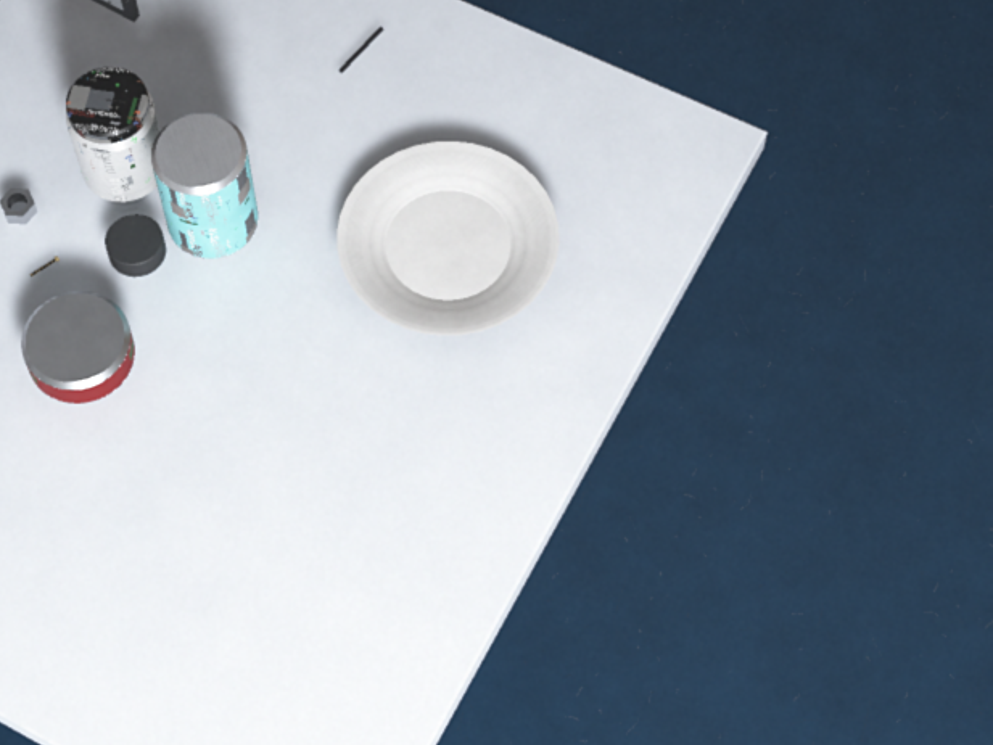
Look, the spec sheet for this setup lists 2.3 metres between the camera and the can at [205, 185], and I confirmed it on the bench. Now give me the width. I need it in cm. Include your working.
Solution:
Distance from the camera = 230.0 cm, as given
Edges: (160, 197), (250, 174)
Size in the image = sqrt((250 - 160)^2 + (197 - 174)^2) = 93 px
Focal length: about 2160 px
Physical size = distance from the camera * size in the image / focal length = 230.0 * 93 / 2160 = 9.9 cm
